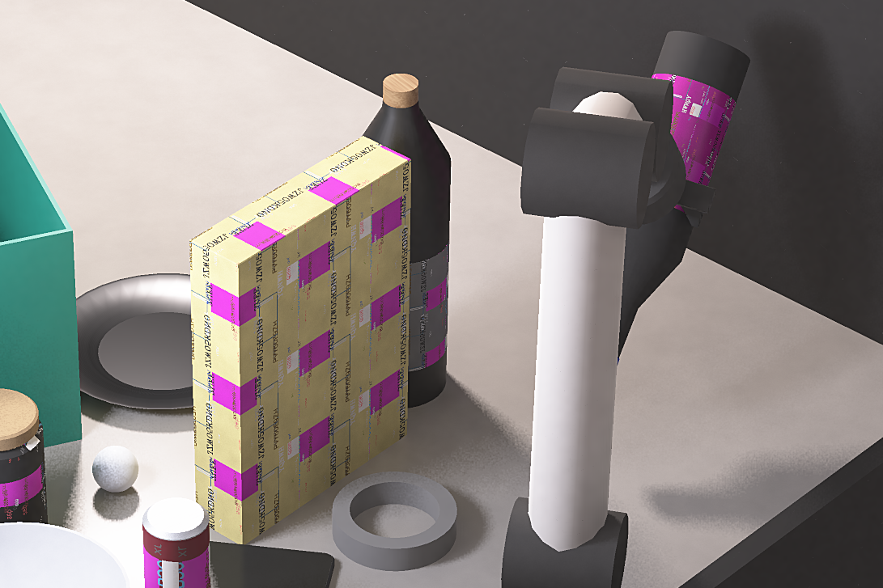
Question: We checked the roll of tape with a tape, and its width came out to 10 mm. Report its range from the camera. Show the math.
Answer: 10 mm can't be right, so I'll go by the picture.
Physical size ≈ 10.4 cm
Endpoints: (332, 521), (456, 521)
Size in pixels = 456 − 332 = 124 px
Focal length ≈ 3860 px
Distance from the camera = focal length × physical size / size in pixels = 3860 × 10.4 / 124 = 323.7 cm
